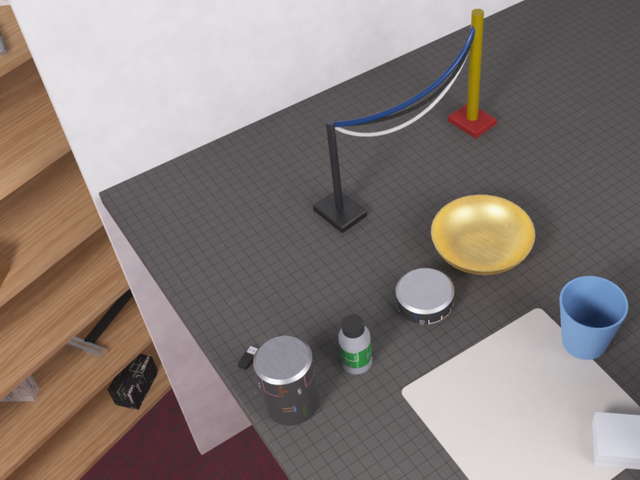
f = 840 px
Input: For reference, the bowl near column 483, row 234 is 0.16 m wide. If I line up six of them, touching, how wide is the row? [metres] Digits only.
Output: 0.96
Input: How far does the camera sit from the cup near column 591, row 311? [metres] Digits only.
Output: 1.194
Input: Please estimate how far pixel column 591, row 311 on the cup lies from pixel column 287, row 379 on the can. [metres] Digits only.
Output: 0.447
